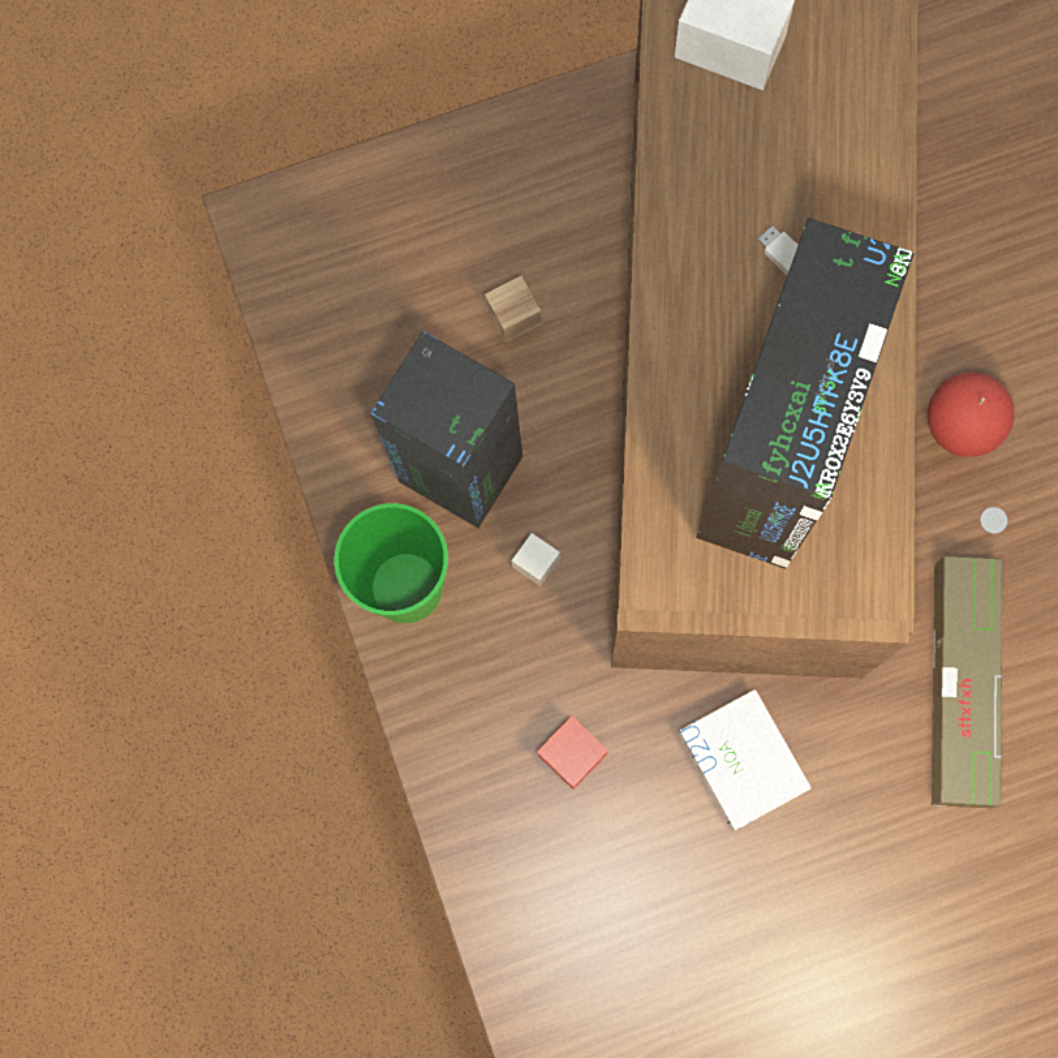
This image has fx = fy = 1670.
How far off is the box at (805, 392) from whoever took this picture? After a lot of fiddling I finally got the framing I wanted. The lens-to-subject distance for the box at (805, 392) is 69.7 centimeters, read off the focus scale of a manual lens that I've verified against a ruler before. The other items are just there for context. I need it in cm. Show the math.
Depth = 69.7 cm (from the question)
No estimate is needed, so the answer is 69.7 cm.
